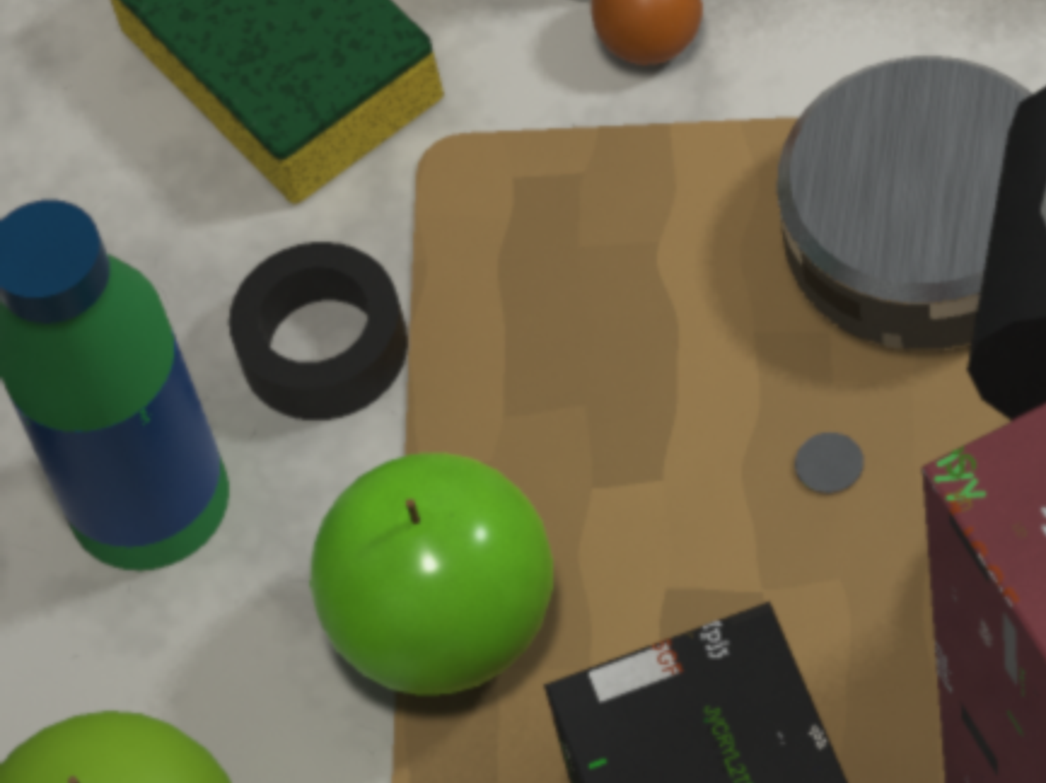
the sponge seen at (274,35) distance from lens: 1197 mm
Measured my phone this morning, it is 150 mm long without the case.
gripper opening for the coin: 19 mm
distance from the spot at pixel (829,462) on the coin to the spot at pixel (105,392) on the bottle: 210 mm
